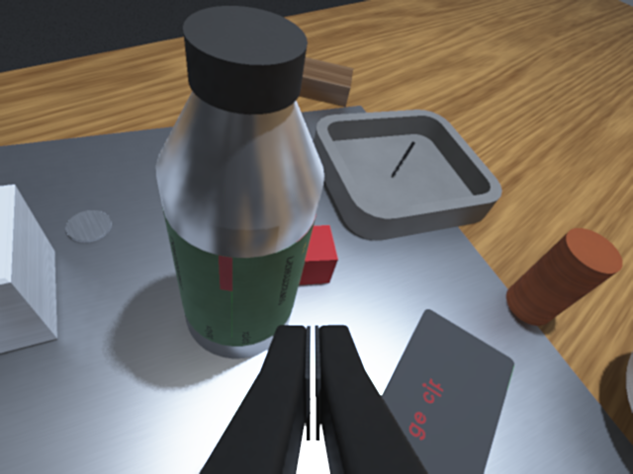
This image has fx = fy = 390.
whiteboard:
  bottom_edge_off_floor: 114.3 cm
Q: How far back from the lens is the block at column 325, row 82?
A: 32.6 cm
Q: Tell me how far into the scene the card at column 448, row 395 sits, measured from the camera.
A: 19.3 cm
